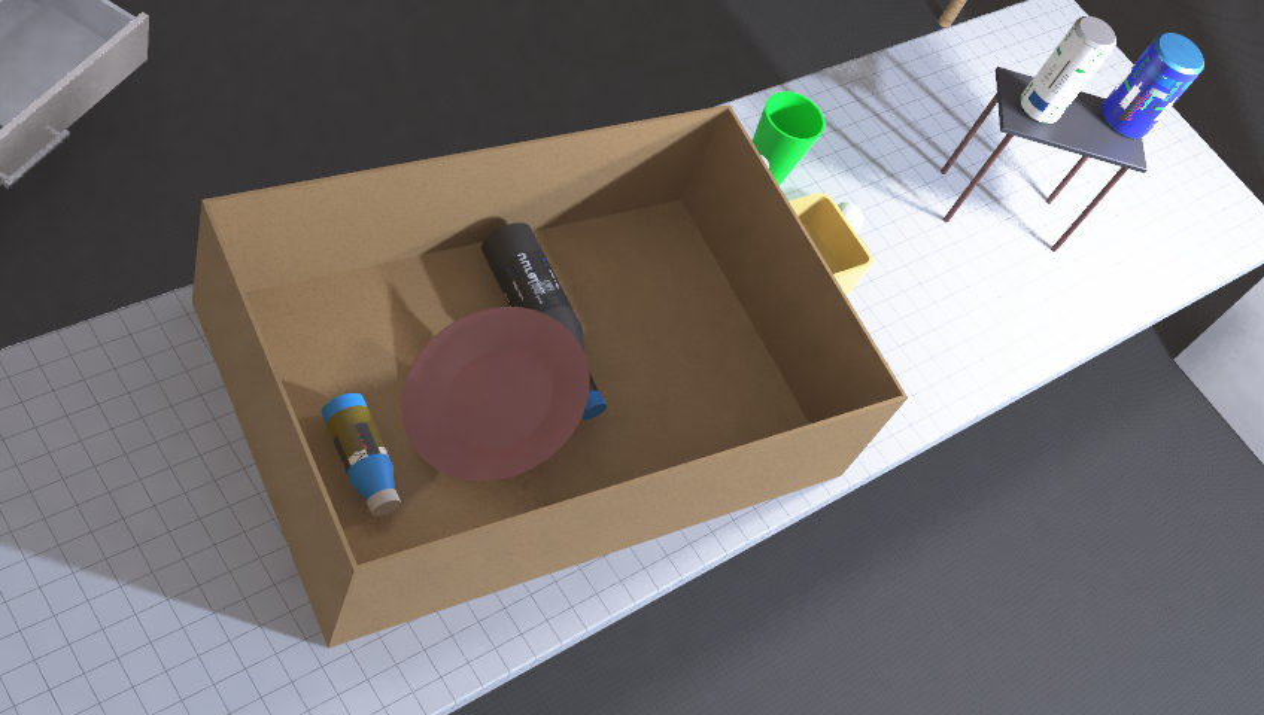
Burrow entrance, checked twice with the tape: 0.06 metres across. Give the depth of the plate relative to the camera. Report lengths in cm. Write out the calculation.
Actual span ≈ 19.6 cm
Endpoints: (428, 461), (563, 326)
Apparent span = √((563 − 428)² + (461 − 326)²) = 191 px
Focal length ≈ 1480 px
Depth = focal length × actual span ÷ apparent span = 1480 × 19.6 ÷ 191 = 151.9 cm
